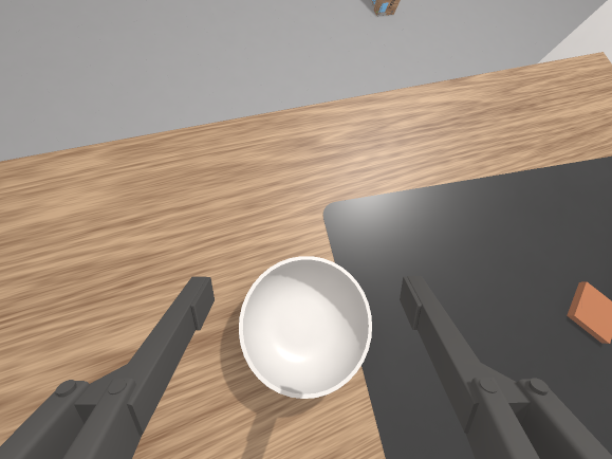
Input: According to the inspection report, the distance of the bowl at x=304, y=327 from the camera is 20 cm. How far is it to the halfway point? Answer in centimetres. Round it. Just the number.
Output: 10
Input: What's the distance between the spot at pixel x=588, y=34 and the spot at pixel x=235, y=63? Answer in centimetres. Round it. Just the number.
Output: 123
